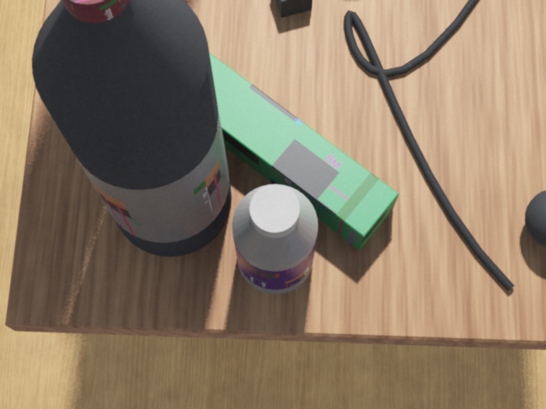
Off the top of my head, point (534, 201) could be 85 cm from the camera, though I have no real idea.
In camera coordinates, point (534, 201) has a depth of 64.5 cm.
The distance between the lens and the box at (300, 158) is 64.8 cm.
